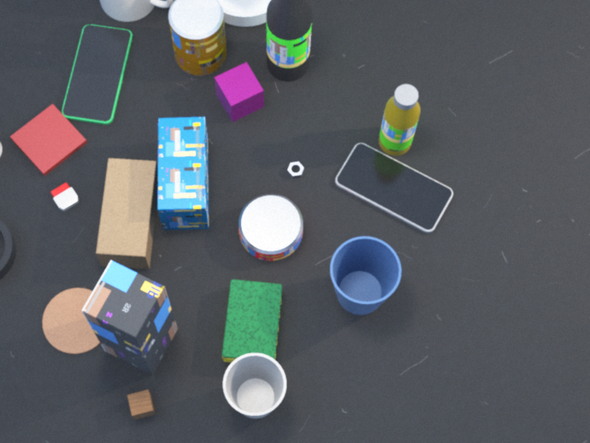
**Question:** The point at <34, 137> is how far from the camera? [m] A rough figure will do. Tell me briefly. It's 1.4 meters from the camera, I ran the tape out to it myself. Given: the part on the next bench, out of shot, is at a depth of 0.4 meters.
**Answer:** From what you told me, 1.4 meters.

